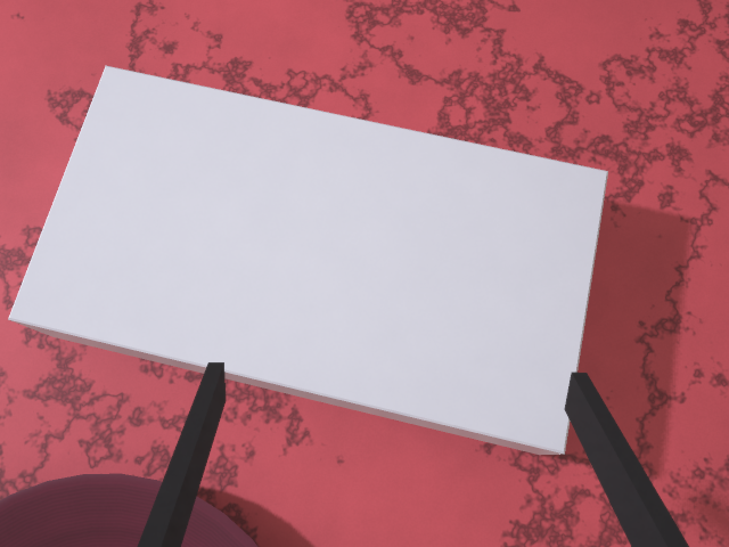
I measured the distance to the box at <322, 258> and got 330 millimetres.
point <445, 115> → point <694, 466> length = 237 millimetres
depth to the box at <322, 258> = 330 millimetres
